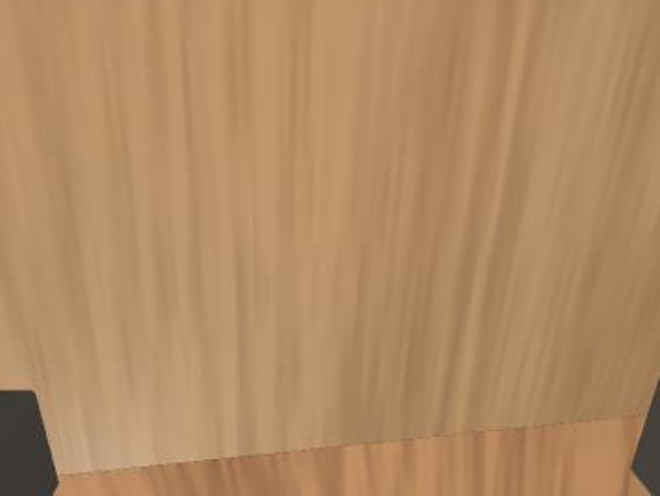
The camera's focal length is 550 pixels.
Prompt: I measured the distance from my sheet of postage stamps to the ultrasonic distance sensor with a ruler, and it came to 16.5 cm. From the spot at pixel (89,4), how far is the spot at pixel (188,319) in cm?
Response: 6.4 cm

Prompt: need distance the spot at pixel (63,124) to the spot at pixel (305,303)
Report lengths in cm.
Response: 6.1 cm

